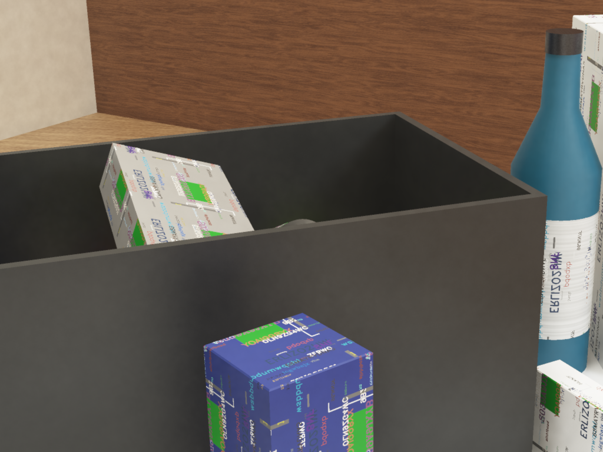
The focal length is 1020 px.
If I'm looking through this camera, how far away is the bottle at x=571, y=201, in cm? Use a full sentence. The bottle at x=571, y=201 is at a depth of 84.2 centimeters.
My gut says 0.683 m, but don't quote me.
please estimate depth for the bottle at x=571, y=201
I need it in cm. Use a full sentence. In camera coordinates, the bottle at x=571, y=201 has a depth of 84.2 centimeters.
